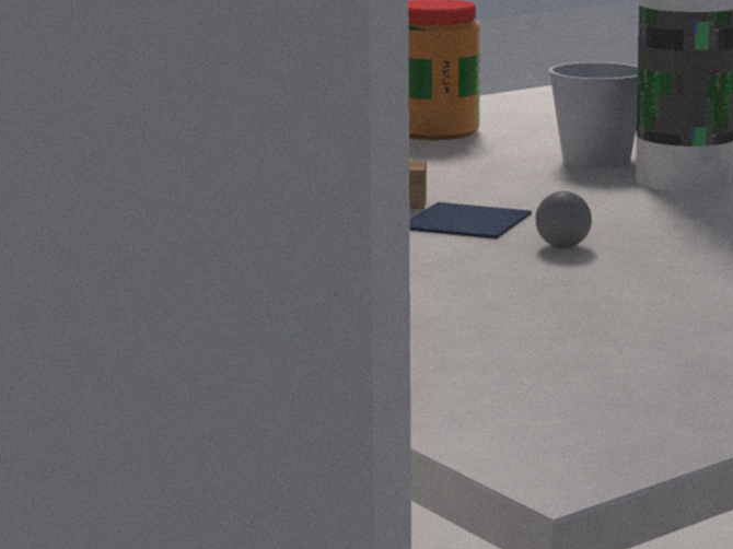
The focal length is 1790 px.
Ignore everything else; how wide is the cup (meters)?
0.07
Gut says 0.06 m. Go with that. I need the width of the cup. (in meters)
0.07
